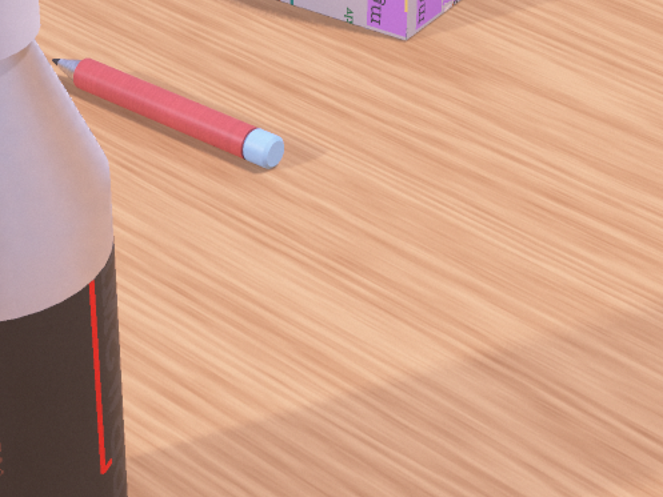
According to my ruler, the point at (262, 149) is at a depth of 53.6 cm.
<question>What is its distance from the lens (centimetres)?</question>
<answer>The stated value is 53.6 cm.</answer>
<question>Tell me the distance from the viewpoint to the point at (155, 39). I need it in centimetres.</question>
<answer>That's 60.5 cm.</answer>
